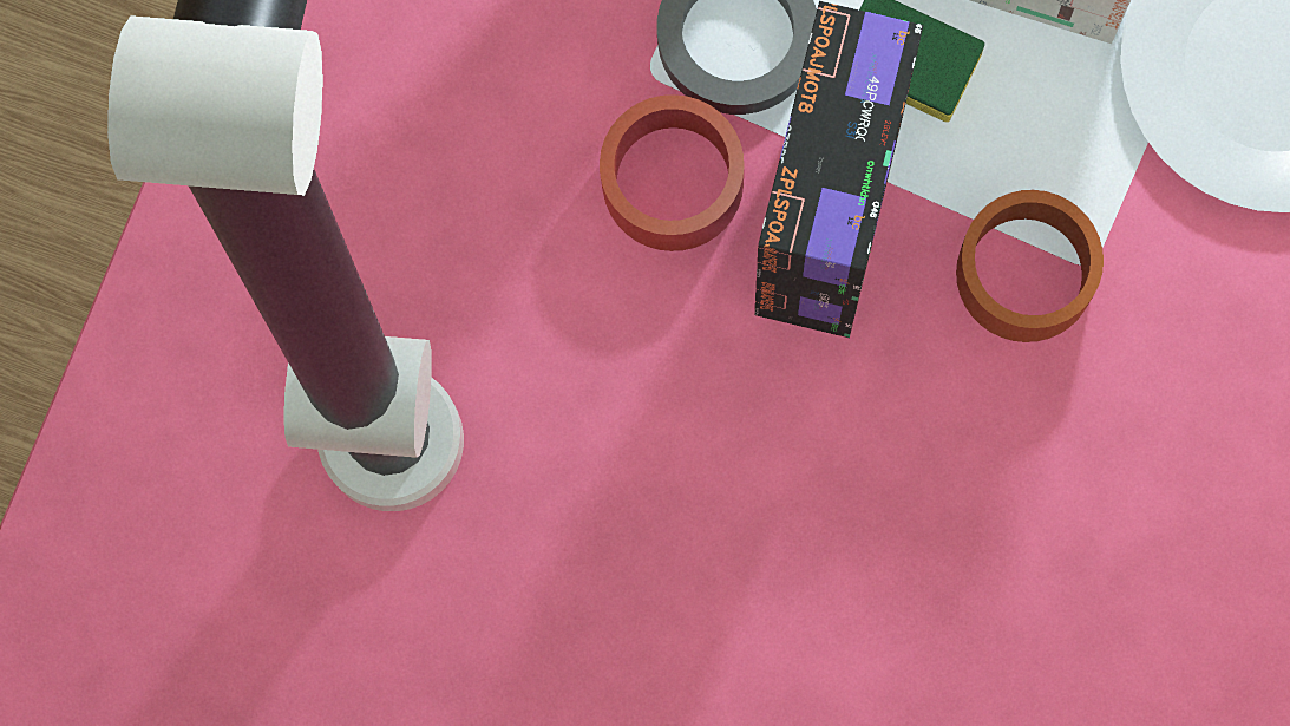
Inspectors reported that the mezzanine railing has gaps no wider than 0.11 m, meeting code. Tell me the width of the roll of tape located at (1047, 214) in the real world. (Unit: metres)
0.09 m
